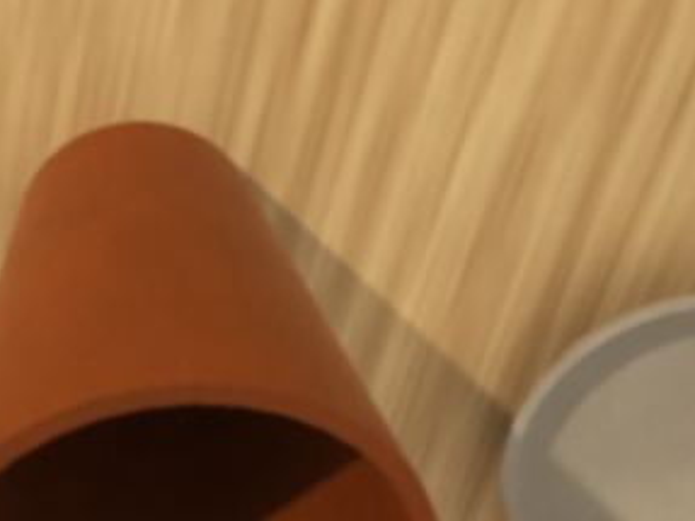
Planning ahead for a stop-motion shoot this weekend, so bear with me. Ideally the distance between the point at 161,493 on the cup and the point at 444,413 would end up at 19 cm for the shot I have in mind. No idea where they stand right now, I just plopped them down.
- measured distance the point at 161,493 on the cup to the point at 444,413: 9 cm.
